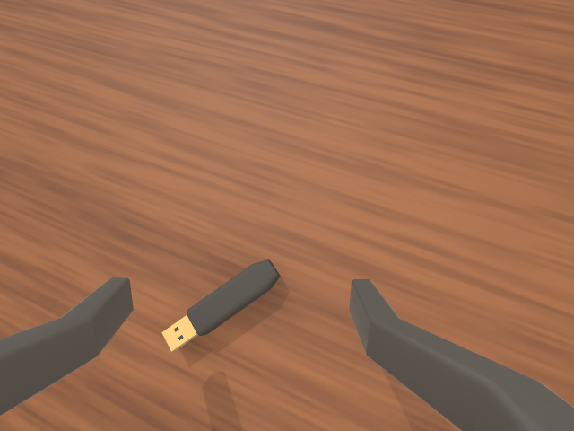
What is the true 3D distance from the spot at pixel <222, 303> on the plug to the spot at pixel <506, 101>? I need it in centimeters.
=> 14.3
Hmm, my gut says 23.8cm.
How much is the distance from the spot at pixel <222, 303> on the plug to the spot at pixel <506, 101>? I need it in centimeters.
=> 14.3
